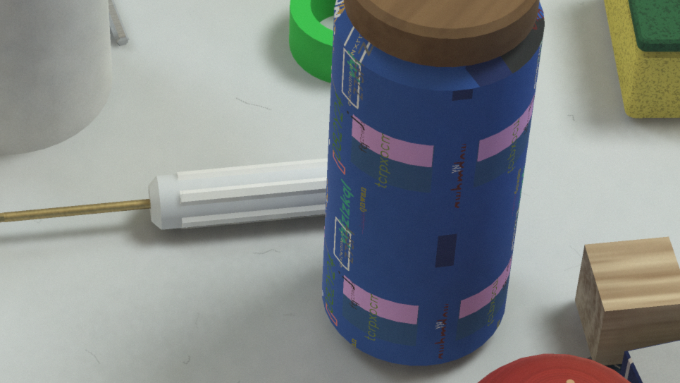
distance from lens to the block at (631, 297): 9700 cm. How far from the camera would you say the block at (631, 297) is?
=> Roughly 71 cm. The 9700 cm figure must have the wrong number or unit.
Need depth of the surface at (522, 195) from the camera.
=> 77.7 cm
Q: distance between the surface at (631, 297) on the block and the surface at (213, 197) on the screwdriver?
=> 14.6 cm
